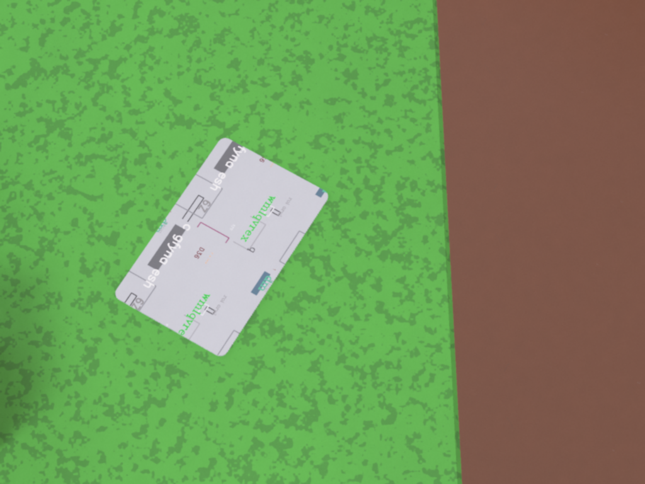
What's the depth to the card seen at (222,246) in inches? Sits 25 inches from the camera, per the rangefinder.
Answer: 25 inches
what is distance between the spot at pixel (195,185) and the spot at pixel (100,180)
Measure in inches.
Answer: 1.3 inches
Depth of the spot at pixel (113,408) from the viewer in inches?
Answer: 24.1 inches
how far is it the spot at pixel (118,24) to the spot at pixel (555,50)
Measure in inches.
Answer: 30.7 inches
